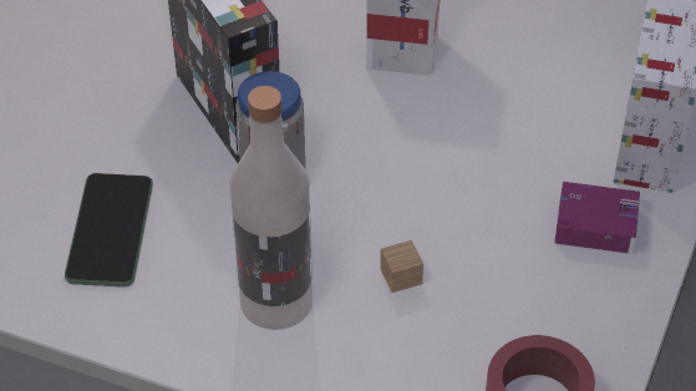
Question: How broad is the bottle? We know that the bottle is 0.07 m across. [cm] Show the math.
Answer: Real span ≈ 7.0 cm (your figure)
No estimate is needed, so the answer is 7.0 cm.
